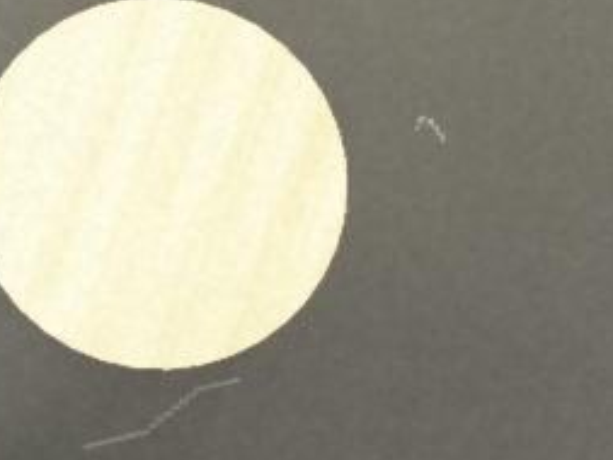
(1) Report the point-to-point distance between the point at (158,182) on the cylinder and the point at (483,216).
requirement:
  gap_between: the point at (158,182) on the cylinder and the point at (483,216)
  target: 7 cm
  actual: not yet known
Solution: 5.5 cm
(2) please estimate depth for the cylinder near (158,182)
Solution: 12.7 cm
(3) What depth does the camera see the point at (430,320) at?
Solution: 16.4 cm
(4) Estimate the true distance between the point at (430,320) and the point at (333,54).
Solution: 3.8 cm
